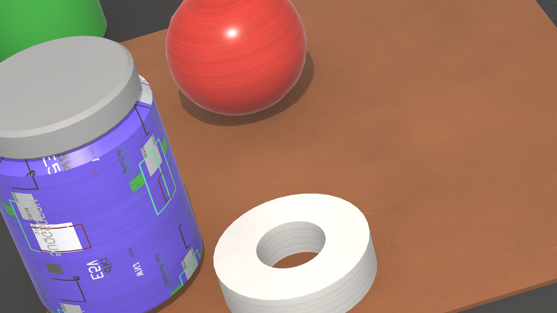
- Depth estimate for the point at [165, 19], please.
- Somewhere near 82.8 cm.
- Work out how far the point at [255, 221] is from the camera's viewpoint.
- It's 60.8 cm away.
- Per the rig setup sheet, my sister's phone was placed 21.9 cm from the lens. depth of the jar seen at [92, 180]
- About 55 cm from the camera.
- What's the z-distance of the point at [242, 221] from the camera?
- Close to 61 cm.
